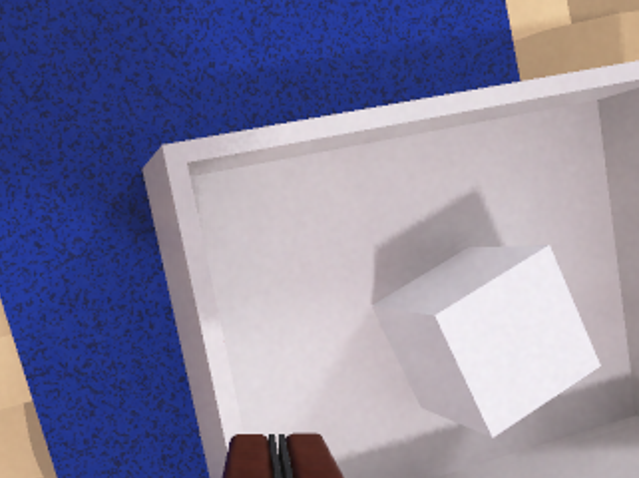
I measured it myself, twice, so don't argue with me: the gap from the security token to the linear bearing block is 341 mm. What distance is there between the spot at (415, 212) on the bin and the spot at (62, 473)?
195 mm
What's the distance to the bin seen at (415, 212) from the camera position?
325 mm
